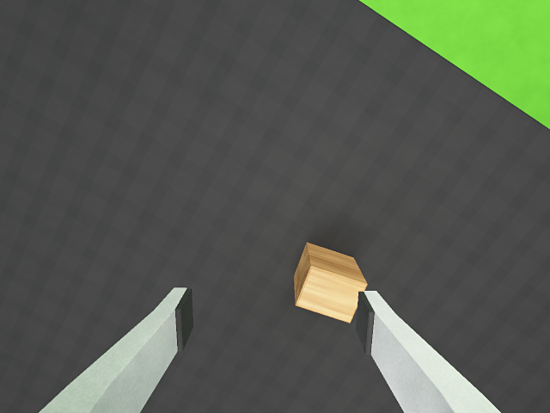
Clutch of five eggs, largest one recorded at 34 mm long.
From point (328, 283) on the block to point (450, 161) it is 154 mm.
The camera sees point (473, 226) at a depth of 299 mm.
